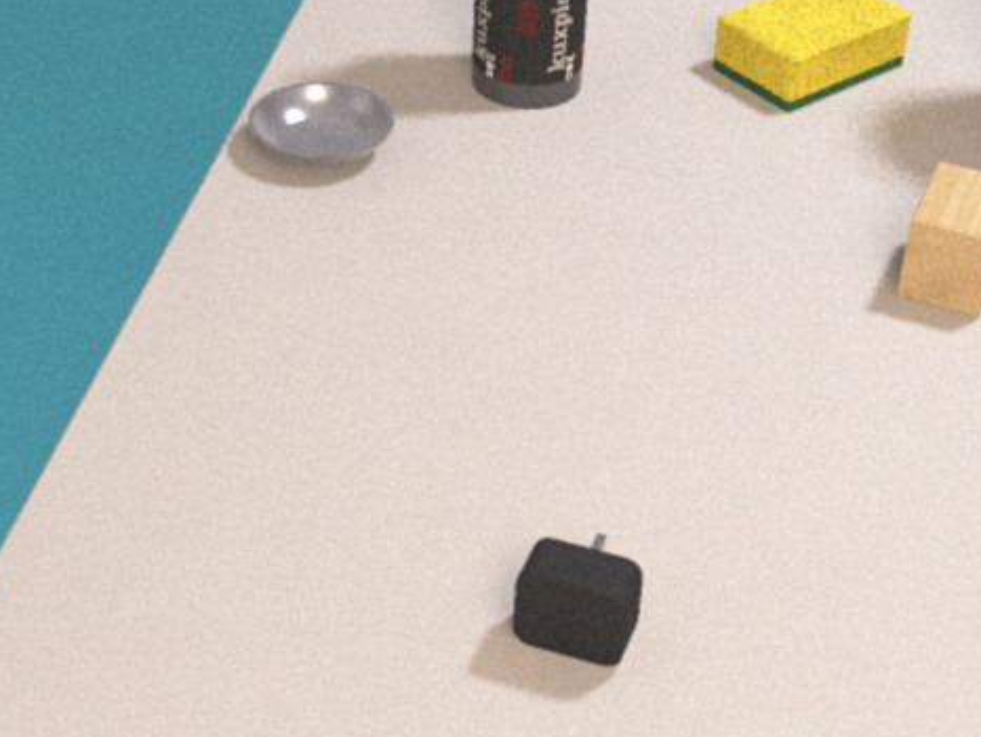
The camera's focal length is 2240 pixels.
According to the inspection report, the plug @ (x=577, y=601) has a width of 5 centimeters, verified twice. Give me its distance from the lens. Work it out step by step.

Actual size ≈ 5.0 cm (your figure)
Opposite edges: (519, 577), (639, 610)
Size in the image = √((639 - 519)² + (610 - 577)²) = 124 px
Depth = focal length · actual size / size in the image = 2240 · 5.0 / 124 = 90.3 cm
